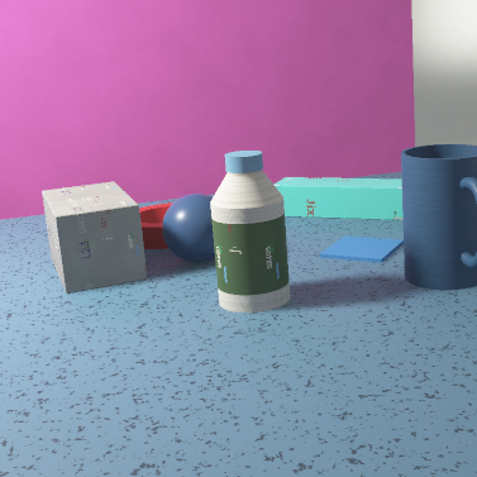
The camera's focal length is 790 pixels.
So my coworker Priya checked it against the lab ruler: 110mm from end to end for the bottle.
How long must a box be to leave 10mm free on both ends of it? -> 130mm.
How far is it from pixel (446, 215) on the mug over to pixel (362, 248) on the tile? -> 126mm.
